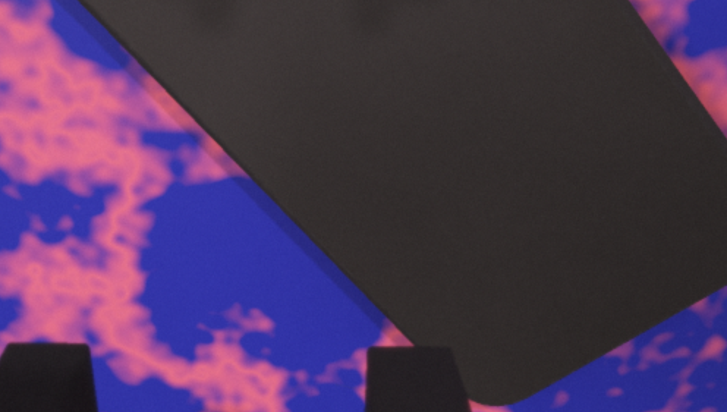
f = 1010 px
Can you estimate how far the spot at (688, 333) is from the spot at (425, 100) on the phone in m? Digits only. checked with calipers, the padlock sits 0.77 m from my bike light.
0.085

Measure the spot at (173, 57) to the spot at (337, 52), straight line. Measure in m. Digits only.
0.03

